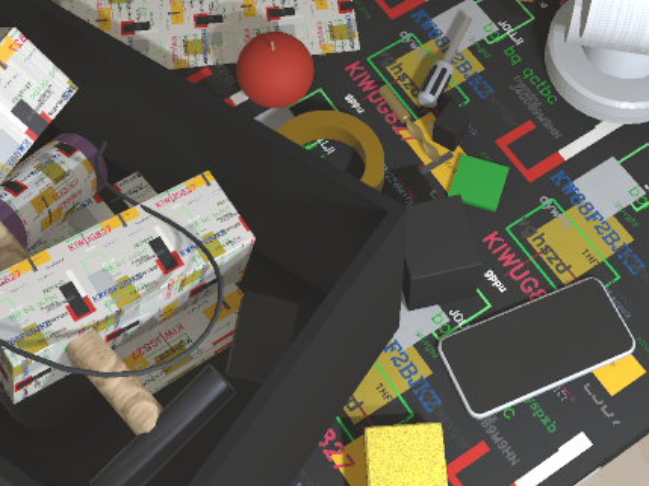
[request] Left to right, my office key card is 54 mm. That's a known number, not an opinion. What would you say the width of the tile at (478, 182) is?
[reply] About 45 mm.
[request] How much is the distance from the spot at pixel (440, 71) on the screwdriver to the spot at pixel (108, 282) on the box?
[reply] About 422 mm.
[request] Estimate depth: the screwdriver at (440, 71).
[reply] About 1167 mm.
